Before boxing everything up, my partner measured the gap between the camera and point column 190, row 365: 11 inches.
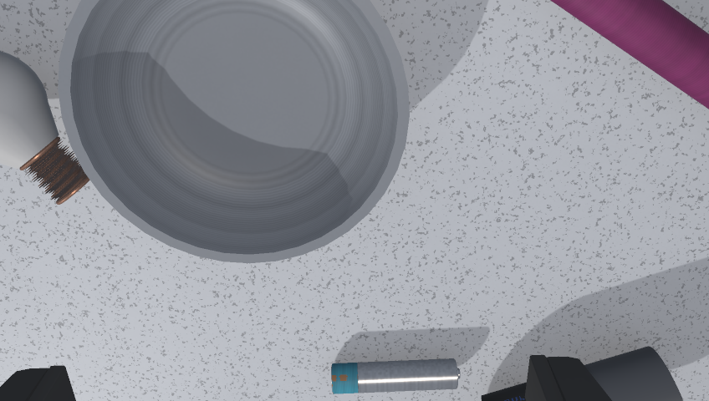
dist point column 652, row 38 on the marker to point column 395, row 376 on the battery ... 6.6 inches
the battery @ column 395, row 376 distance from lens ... 10.6 inches
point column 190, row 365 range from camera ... 11 inches
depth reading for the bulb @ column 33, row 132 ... 7.9 inches
